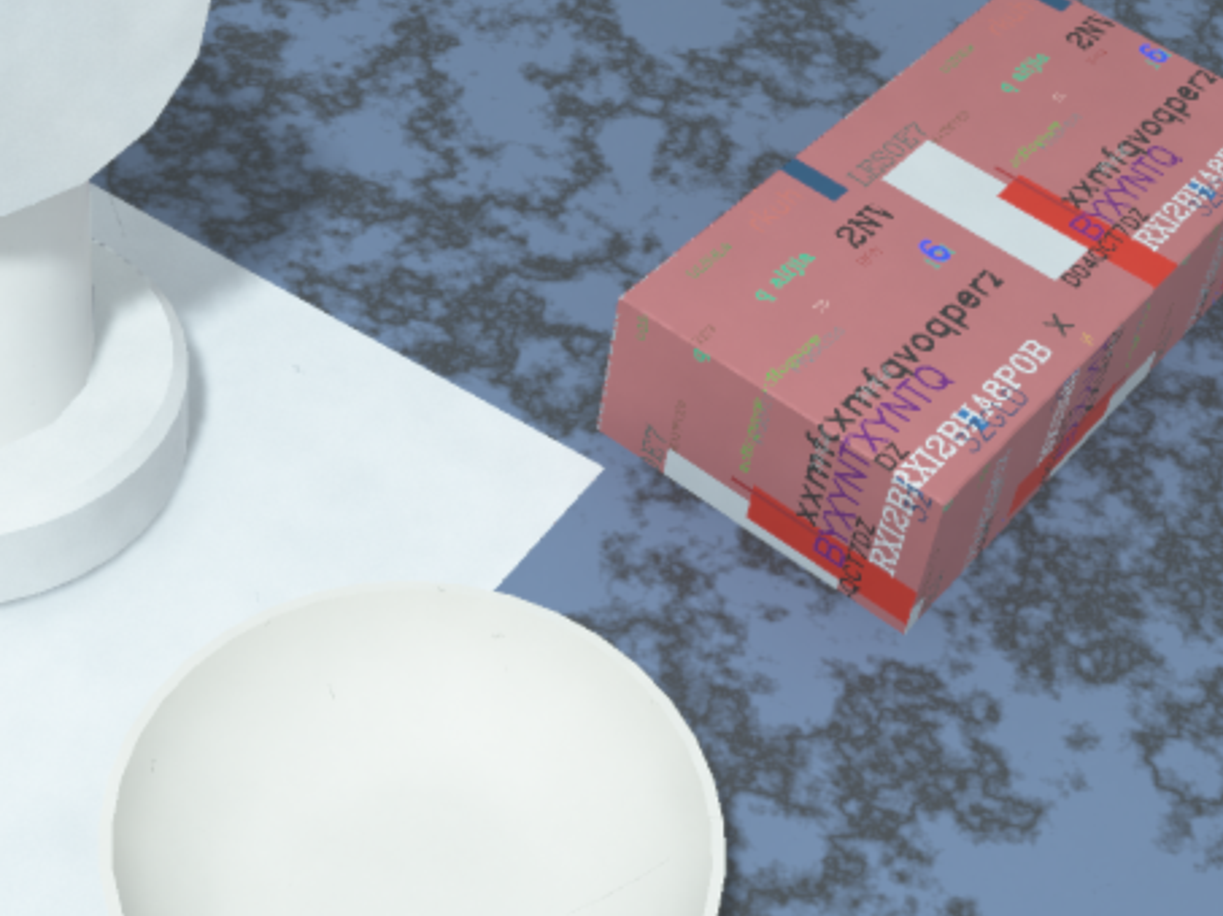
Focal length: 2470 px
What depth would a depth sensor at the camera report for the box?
approximately 0.705 metres
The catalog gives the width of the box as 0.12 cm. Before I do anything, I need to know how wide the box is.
That 0.12 cm doesn't fit this picture. I'd estimate 0.119 metres.
